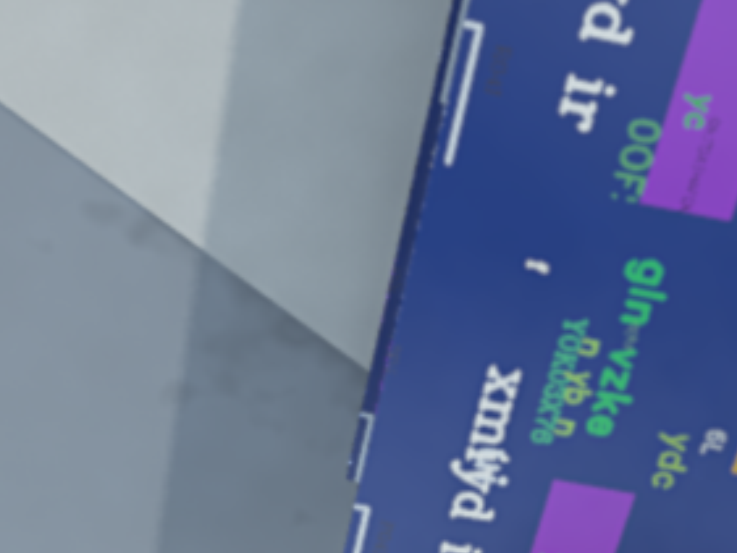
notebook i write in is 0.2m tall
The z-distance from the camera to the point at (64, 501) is 0.168m.
